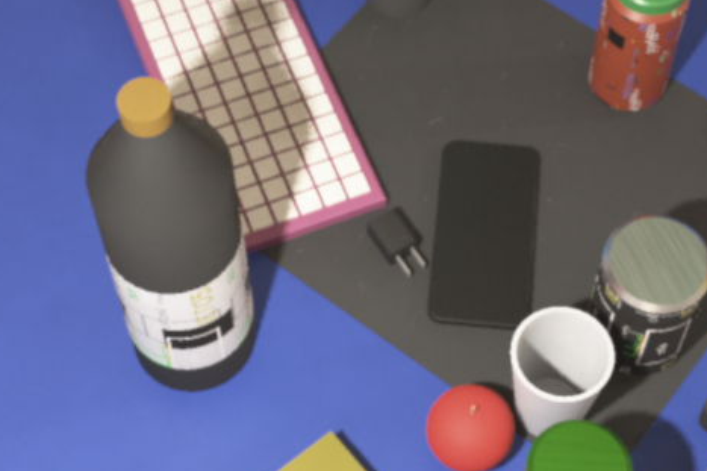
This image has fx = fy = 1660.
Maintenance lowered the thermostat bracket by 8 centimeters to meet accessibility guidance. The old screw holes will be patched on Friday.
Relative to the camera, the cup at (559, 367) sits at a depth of 116 centimeters.
